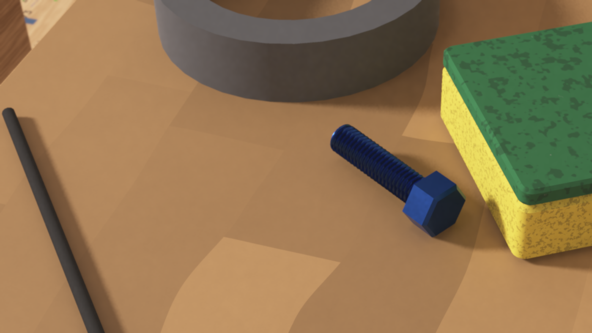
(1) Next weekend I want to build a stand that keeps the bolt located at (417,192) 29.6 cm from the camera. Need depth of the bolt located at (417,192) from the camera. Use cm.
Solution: Around 34.4 cm
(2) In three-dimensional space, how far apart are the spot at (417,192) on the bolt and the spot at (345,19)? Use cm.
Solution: Around 7.8 cm
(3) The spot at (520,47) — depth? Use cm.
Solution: Around 37.2 cm
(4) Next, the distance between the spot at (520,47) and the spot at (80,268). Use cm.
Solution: Around 15 cm
